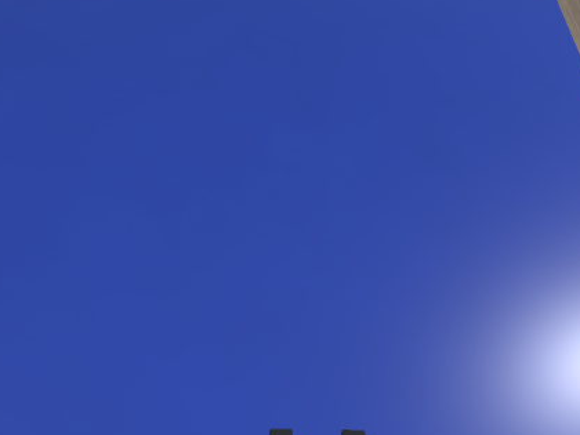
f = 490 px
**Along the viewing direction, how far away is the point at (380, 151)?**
~36.1 cm

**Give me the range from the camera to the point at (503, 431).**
~24.1 cm

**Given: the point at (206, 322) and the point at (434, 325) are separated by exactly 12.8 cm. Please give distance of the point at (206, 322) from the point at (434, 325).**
12.8 cm

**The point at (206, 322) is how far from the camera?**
~26 cm

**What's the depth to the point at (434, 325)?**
~27.4 cm

